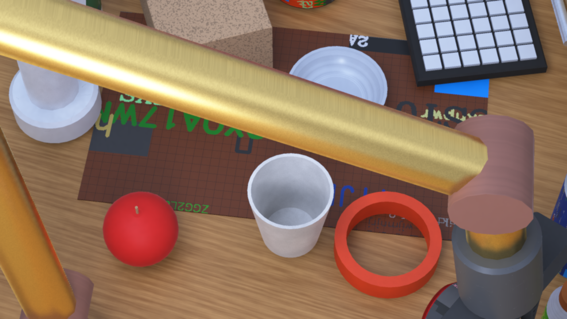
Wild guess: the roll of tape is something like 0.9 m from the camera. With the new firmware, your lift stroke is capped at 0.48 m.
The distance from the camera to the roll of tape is 1.3 m.
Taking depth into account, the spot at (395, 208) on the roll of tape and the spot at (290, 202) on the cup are 0.1 m apart.
